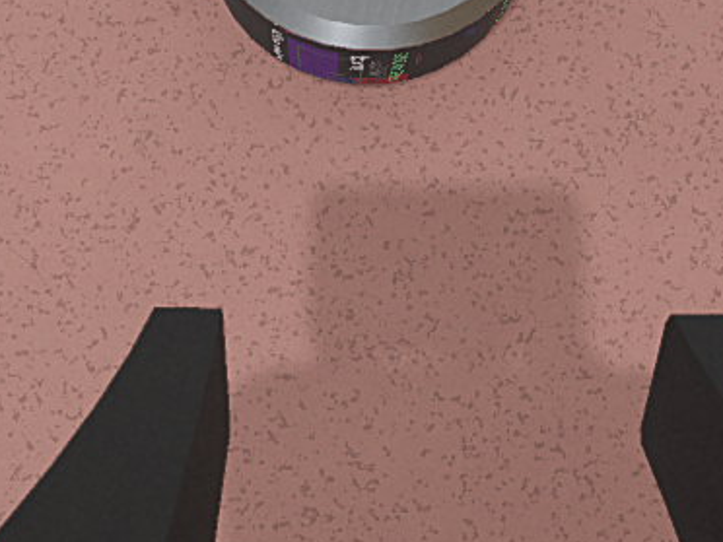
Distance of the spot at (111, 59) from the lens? 22.7 cm
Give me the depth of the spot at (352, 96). 22.8 cm
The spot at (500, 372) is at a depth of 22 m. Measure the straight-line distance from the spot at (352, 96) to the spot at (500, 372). 8 cm
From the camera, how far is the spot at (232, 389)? 22 cm
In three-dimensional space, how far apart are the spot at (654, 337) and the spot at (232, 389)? 10.6 cm
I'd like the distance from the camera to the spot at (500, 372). It looks closer to 22.3 cm, so I'd double-check that 22 m.
